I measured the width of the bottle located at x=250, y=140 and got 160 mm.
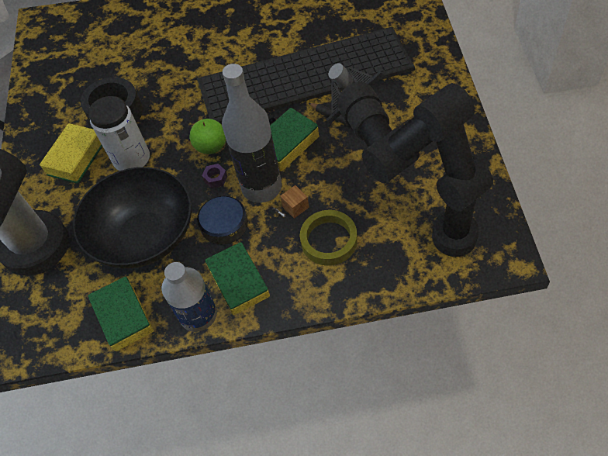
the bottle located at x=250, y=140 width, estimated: 160 mm
